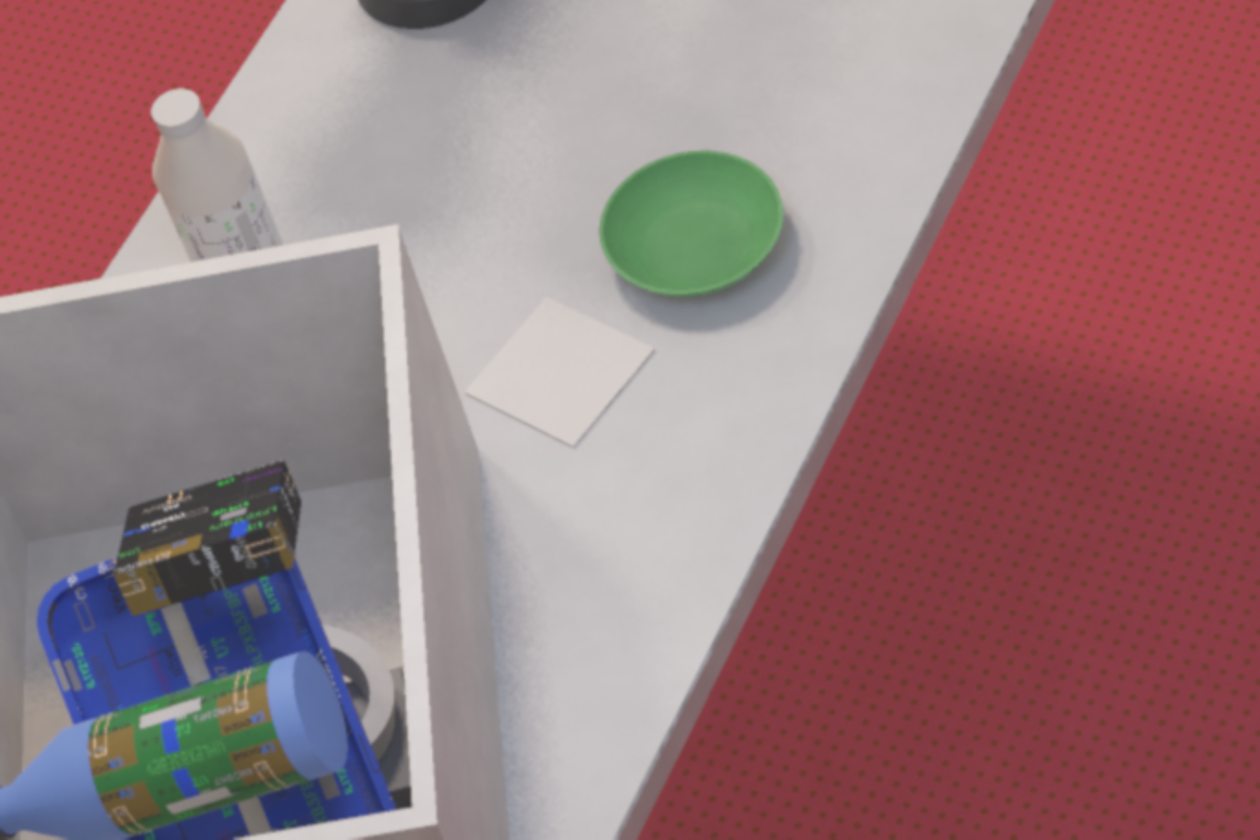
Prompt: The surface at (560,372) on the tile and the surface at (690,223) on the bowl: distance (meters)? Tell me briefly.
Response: Around 0.14 meters, point to point.

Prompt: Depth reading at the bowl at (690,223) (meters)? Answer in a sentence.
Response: I'd say 2.16 meters.

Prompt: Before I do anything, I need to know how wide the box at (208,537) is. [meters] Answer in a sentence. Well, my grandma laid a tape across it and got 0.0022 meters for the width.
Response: Roughly 0.11 meters. The 0.0022 meters figure must have the wrong number or unit.

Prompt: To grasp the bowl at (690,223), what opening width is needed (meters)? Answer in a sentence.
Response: That'd be about 0.12 meters.

